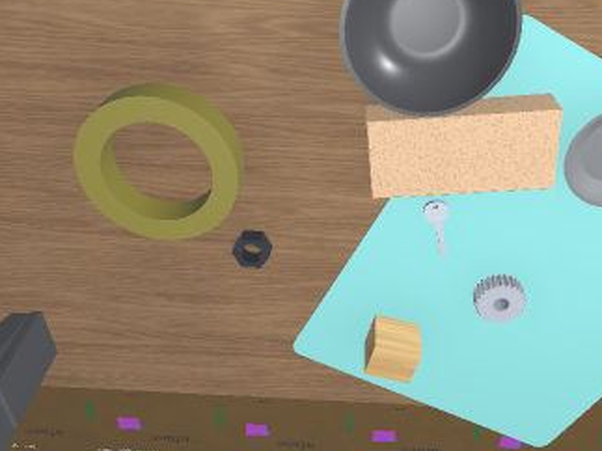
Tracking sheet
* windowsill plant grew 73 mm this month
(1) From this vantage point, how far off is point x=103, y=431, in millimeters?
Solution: About 1750 mm
